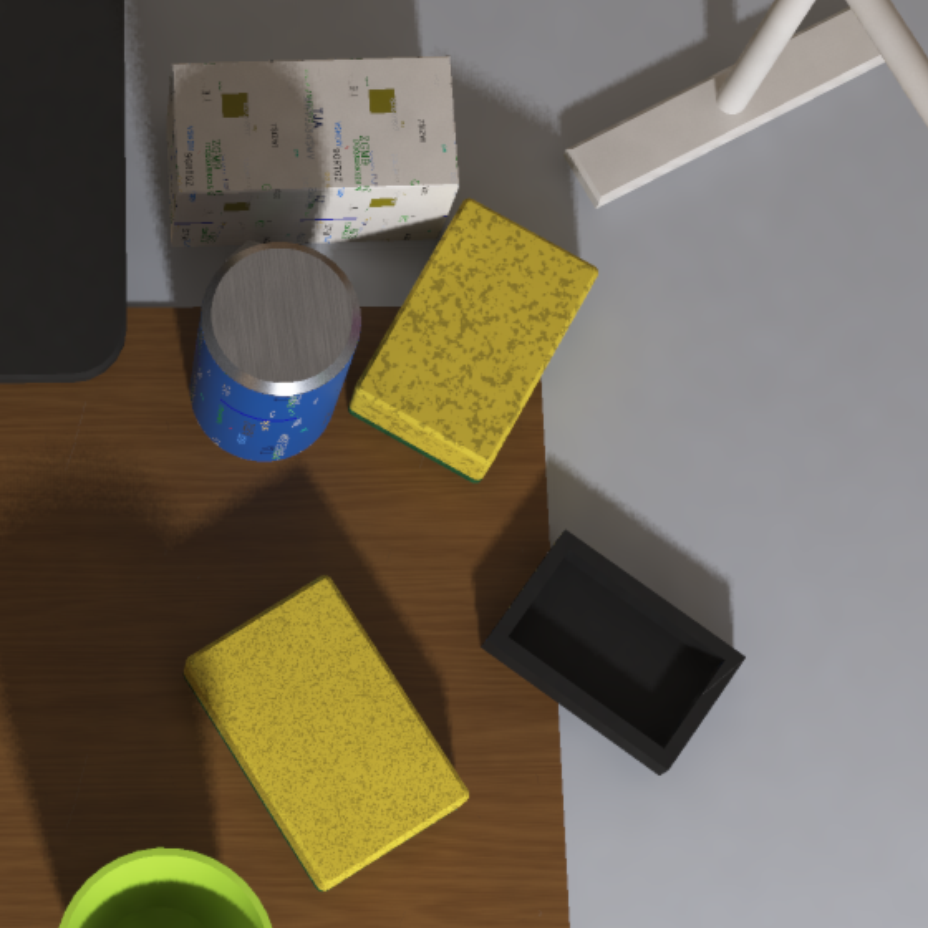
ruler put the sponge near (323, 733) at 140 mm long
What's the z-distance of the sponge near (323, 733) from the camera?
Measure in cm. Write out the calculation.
True span = 14.0 cm (given)
Endpoints: (252, 618), (395, 845)
Span in the image = sqrt((395 - 252)**2 + (845 - 618)**2) = 268 px
Focal length ~ 2680 px
Depth = focal length * true span / span in the image = 2680 * 14.0 / 268 = 140.0 cm
